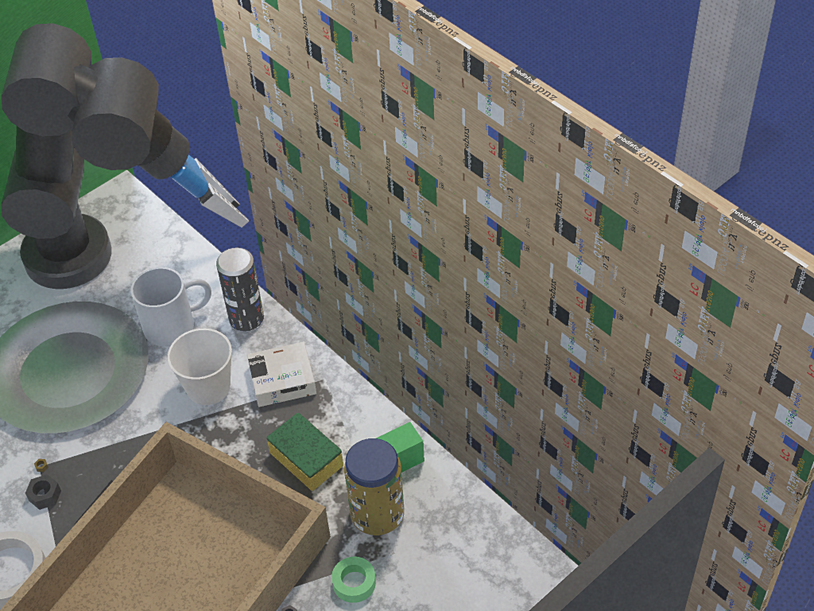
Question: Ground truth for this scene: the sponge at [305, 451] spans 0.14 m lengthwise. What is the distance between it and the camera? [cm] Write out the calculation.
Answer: Physical size = 14.0 cm (as stated)
Edge pixels: (279, 427), (332, 475)
Size in the image = √((332 - 279)² + (475 - 427)²) = 72 px
Focal length ≈ 1310 px
Depth = focal length · physical size / size in the image = 1310 · 14.0 / 72 = 254.7 cm
